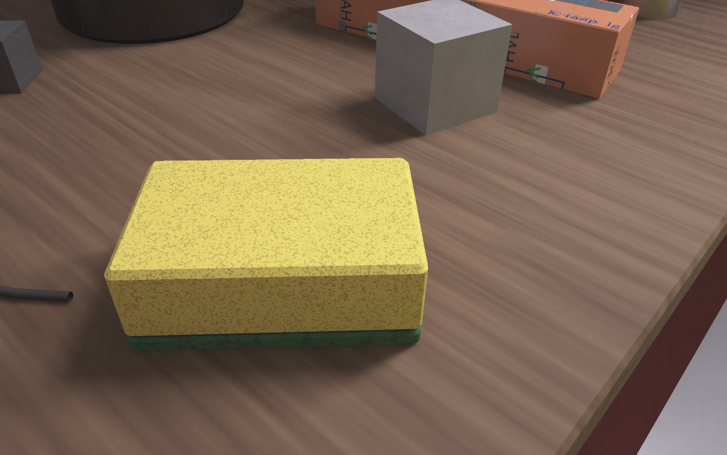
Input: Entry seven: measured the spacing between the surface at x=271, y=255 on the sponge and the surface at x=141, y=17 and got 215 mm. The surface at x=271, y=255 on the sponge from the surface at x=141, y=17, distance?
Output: I get 215 mm.
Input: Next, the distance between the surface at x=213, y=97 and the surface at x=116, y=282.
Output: Straight line: 147 mm.
